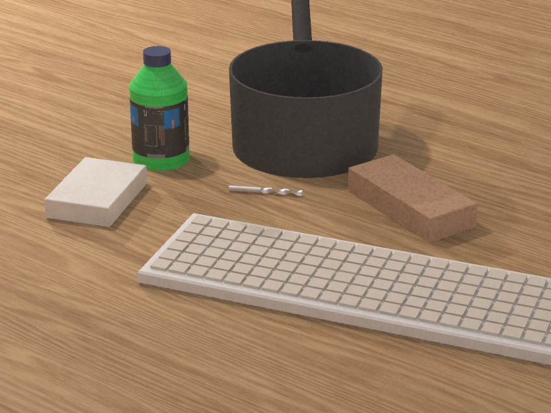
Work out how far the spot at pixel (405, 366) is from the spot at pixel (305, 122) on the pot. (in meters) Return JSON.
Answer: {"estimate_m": 0.38}
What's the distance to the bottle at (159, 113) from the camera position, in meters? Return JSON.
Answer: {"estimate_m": 1.64}
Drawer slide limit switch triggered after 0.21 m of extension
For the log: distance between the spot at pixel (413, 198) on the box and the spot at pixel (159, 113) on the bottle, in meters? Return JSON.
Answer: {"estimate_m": 0.29}
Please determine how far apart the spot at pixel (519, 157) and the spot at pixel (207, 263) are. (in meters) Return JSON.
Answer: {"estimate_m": 0.43}
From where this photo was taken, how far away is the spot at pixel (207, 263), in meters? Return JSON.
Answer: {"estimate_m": 1.46}
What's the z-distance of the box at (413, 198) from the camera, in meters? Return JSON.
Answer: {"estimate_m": 1.55}
